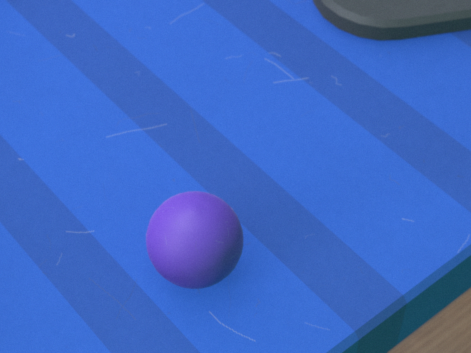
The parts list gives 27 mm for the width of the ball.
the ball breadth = 27 mm
